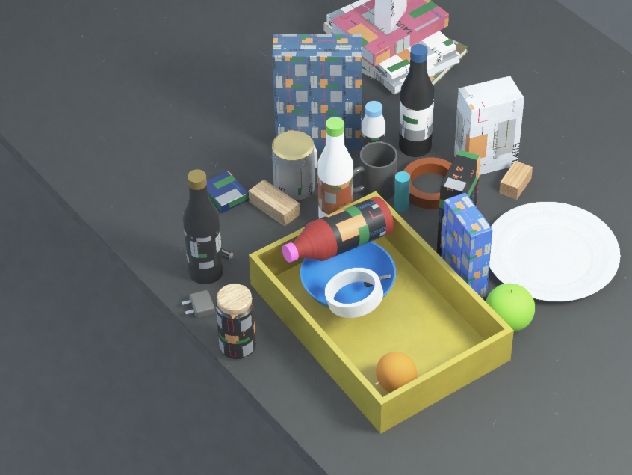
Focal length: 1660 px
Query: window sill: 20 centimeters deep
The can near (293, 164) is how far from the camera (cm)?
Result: 288
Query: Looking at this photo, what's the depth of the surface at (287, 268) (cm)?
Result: 284
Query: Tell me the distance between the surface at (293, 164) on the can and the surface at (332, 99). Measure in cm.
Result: 15
